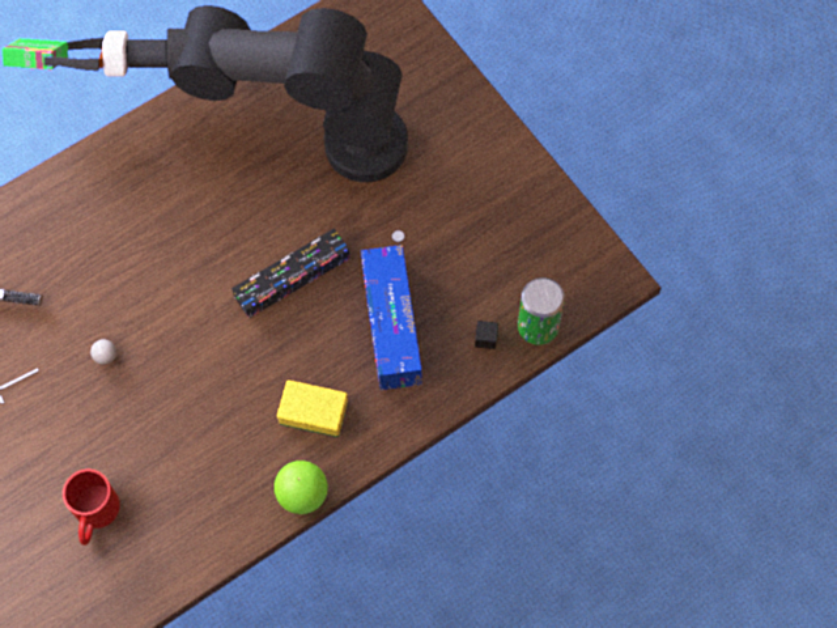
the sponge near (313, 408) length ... 0.3 feet
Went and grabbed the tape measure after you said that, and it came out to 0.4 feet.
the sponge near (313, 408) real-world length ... 0.4 feet
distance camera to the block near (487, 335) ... 9.6 feet
